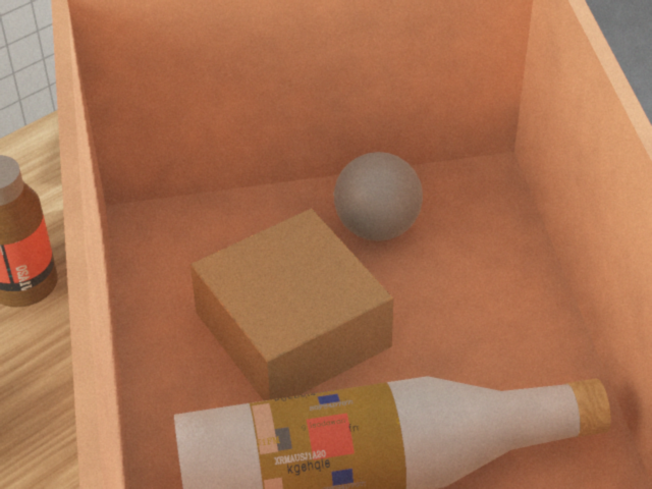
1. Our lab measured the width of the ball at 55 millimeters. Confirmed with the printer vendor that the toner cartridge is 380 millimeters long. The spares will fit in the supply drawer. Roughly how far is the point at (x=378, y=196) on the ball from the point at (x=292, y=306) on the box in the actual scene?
101 millimeters.
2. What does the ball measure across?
55 millimeters.
